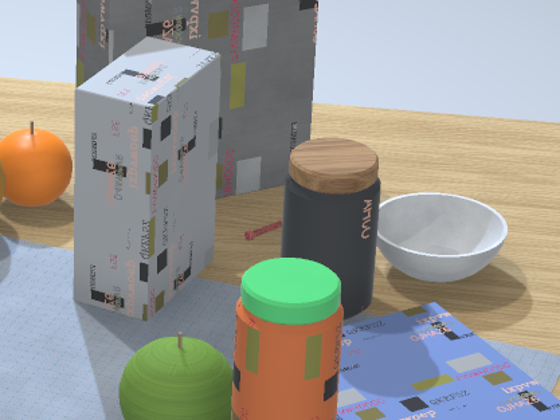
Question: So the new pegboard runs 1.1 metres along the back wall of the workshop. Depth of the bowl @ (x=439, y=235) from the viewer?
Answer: The distance between the lens and the bowl @ (x=439, y=235) is 1.8 metres.

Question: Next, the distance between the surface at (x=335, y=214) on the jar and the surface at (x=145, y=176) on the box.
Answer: A straight line from the surface at (x=335, y=214) on the jar to the surface at (x=145, y=176) on the box would be 0.13 metres long.

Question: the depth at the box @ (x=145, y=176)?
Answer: The depth of the box @ (x=145, y=176) is 1.64 metres.

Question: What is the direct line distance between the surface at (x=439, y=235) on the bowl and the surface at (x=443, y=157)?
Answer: Taking depth into account, the surface at (x=439, y=235) on the bowl and the surface at (x=443, y=157) are 0.15 metres apart.

